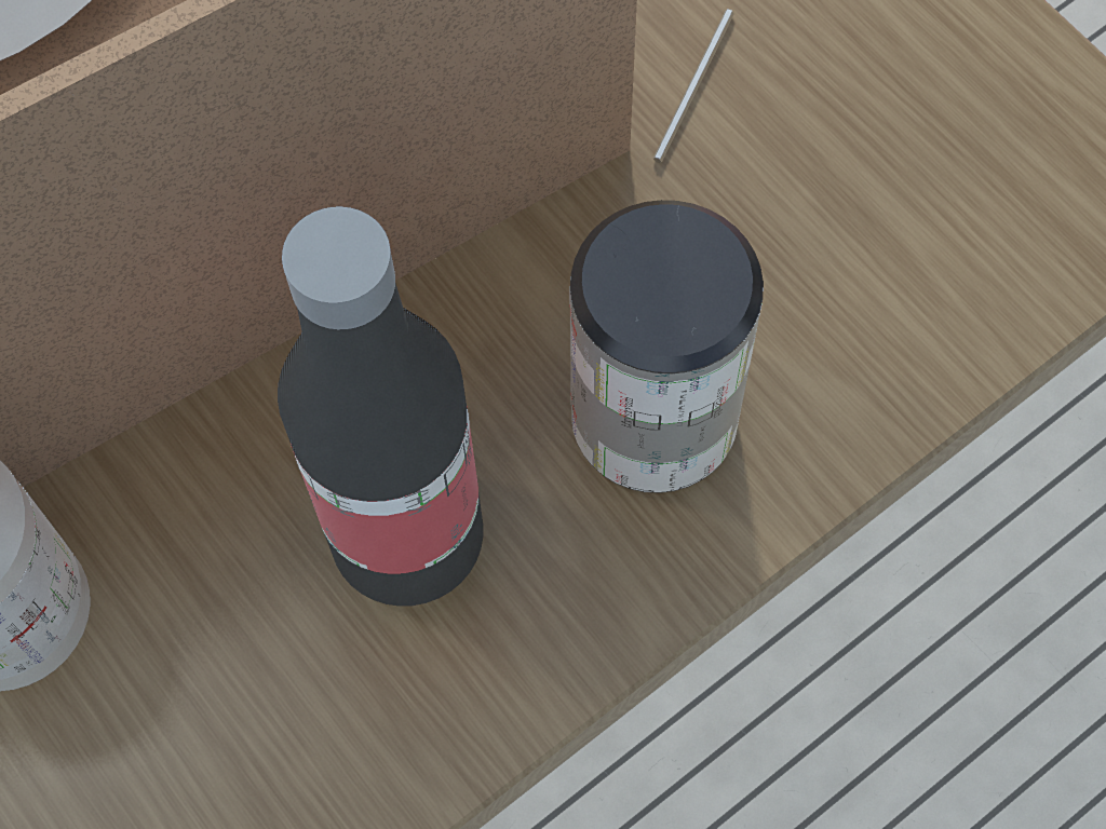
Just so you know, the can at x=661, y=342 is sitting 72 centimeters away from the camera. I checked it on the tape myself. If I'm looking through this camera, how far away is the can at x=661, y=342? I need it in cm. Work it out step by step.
Distance = 72.0 cm (your figure)
No estimate is needed, so the answer is 72.0 cm.
